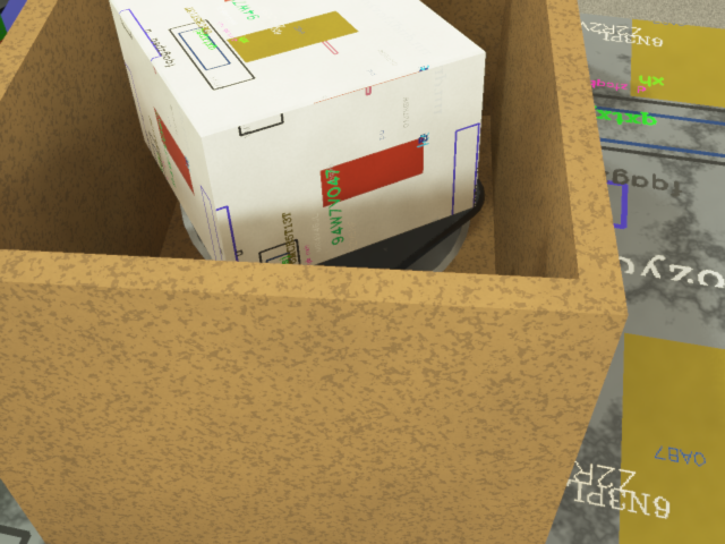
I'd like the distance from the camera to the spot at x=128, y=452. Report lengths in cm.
around 28.8 cm

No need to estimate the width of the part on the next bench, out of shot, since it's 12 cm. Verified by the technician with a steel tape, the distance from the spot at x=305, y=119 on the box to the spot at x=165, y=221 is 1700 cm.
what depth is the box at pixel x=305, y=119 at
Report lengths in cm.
around 24.7 cm

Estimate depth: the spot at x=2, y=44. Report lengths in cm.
around 29.4 cm

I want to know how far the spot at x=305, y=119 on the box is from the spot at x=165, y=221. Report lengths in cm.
It looks closer to 23.5 cm, so I'd double-check that 1700 cm.

